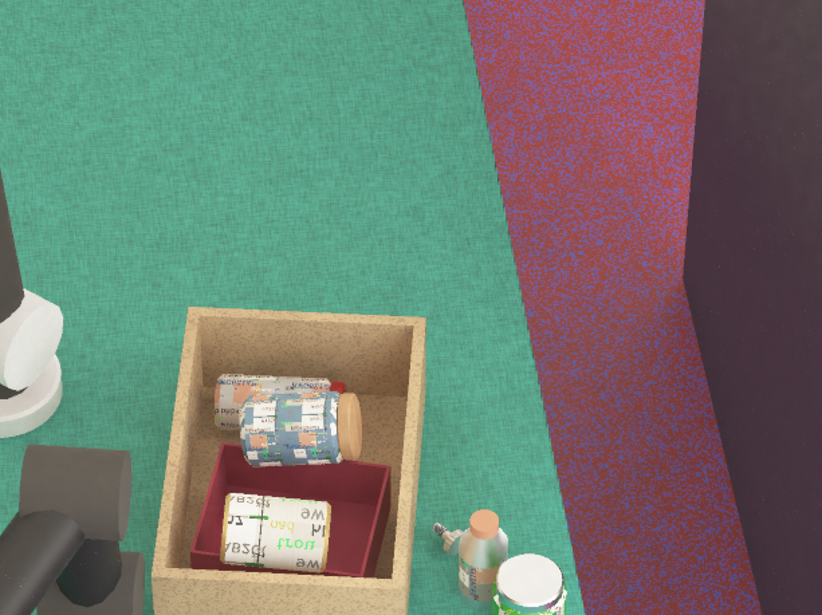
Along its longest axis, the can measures 11 centimeters.
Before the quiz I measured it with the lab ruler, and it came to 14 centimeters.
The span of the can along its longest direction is 14 centimeters.
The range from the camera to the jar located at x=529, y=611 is 500 centimeters.
